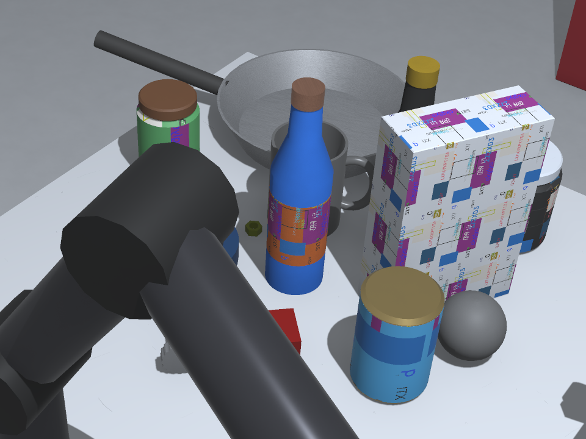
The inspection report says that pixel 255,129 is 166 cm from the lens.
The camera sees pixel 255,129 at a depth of 166 cm.
